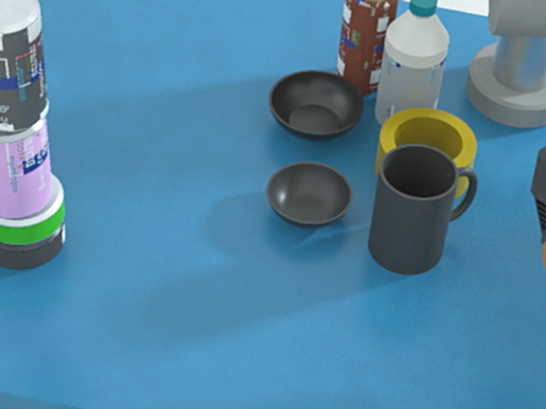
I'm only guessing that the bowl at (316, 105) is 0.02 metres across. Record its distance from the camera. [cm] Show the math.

Actual size ~ 10.7 cm
Edges: (269, 105), (364, 105)
Size in the image = 364 - 269 = 95 px
Focal length ~ 1380 px
Distance = focal length * actual size / size in the image = 1380 * 10.7 / 95 = 155.4 cm
